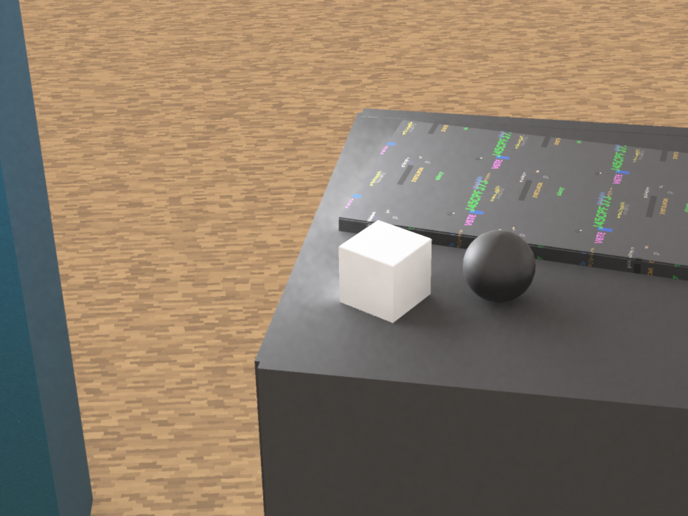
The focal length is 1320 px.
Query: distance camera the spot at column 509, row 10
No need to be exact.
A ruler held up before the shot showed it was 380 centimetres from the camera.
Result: 380 centimetres
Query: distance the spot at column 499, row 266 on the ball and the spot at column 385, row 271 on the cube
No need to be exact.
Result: about 5 centimetres
